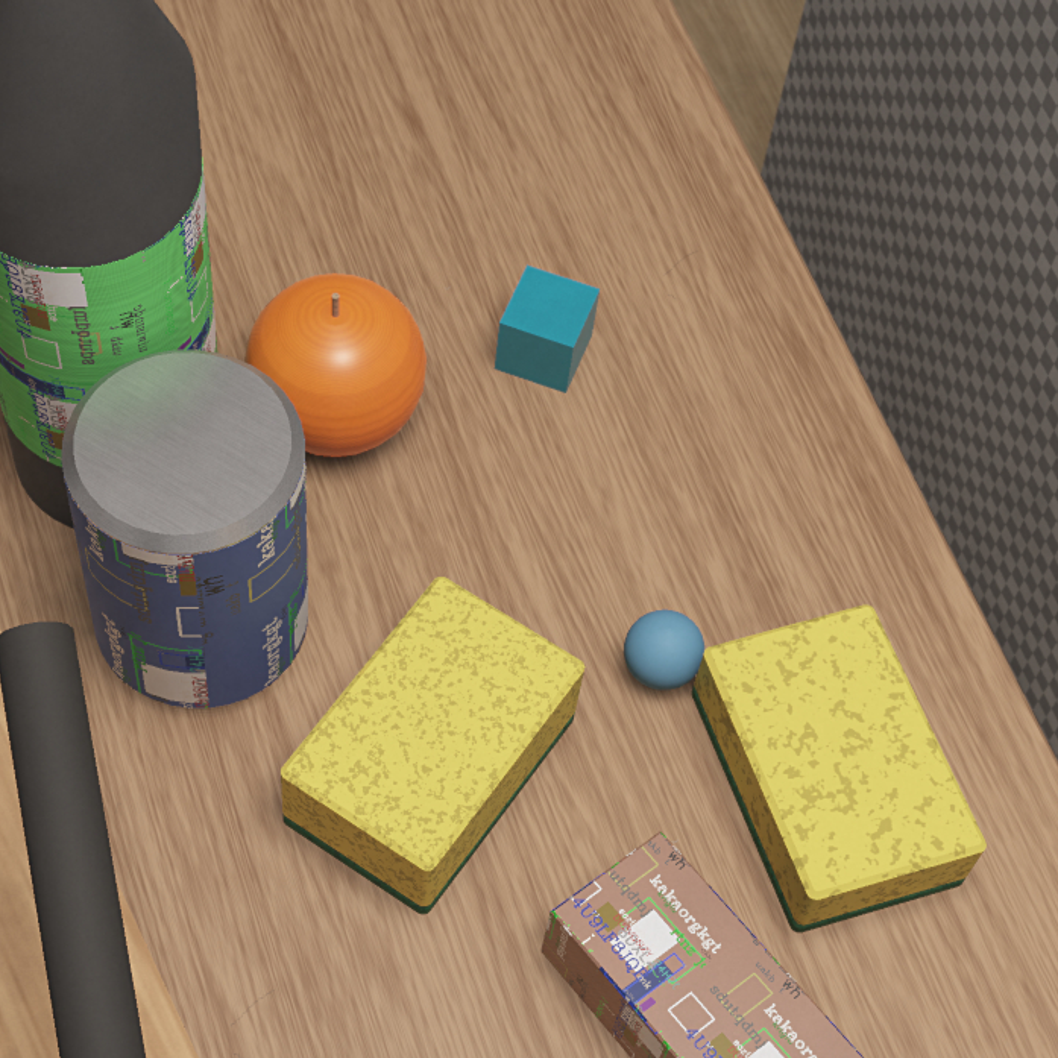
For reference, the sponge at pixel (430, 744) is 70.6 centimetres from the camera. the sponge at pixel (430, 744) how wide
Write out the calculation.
Distance = 70.6 cm (given)
Endpoints: (352, 681), (512, 802)
Size in pixels = √((512 - 352)² + (802 - 681)²) = 201 px
Focal length ≈ 2200 px
Physical size = distance × size in pixels / focal length = 70.6 × 201 / 2200 = 6.5 cm
